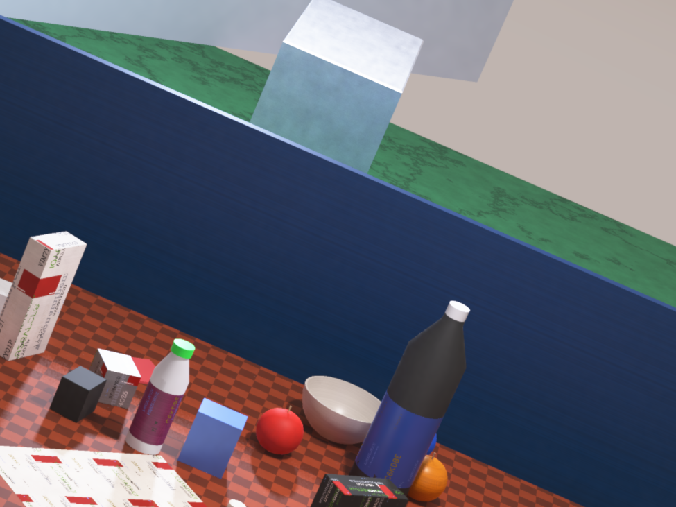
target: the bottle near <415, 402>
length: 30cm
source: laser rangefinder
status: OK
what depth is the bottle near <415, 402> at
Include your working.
True size: about 30.0 cm (your figure)
Edge pixels: (381, 478), (460, 303)
Apparent size = sqrt((460 - 381)^2 + (478 - 303)^2) = 192 px
Focal length: about 2400 px
Depth = focal length * true size / apparent size = 2400 * 30.0 / 192 = 375.0 cm
